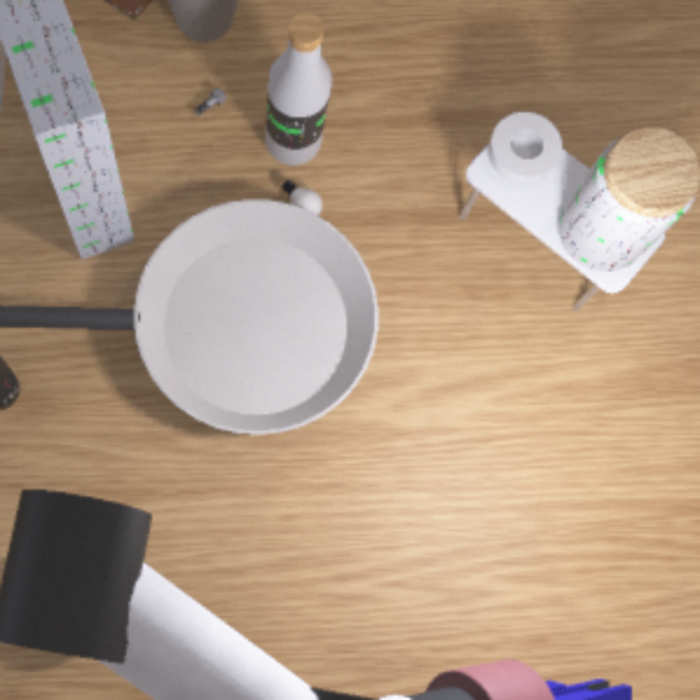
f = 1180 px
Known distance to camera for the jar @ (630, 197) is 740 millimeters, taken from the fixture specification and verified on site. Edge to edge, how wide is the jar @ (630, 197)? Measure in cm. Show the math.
Distance: about 74.0 cm (your figure)
Edge pixels: (595, 164), (664, 233)
Span in the image = sqrt((664 - 595)^2 + (233 - 164)^2) = 98 px
Physical span = distance * span in the image / focal length = 74.0 * 98 / 1180 = 6.1 cm
